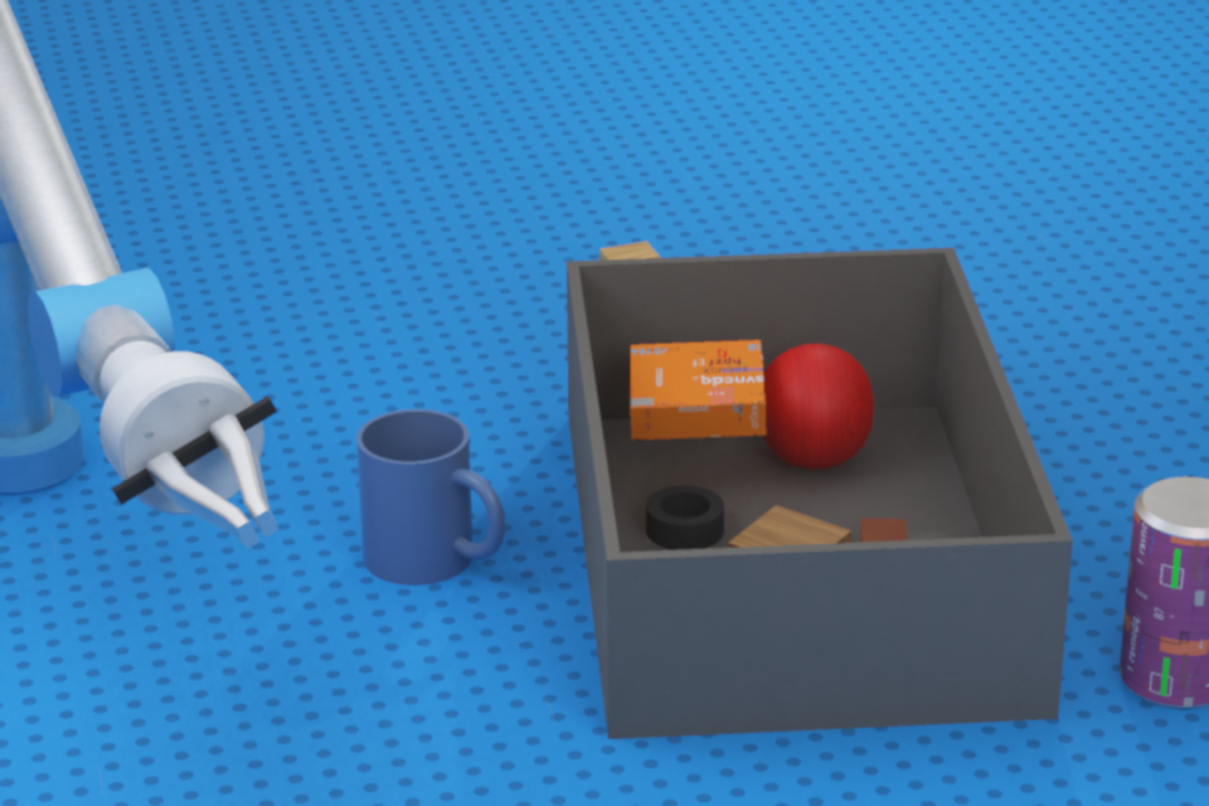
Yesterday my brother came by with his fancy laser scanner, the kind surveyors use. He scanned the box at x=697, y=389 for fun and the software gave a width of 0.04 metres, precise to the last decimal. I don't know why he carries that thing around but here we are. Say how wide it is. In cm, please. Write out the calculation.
Physical size ≈ 4.0 cm (from the question)
No estimate is needed, so the answer is 4.0 cm.
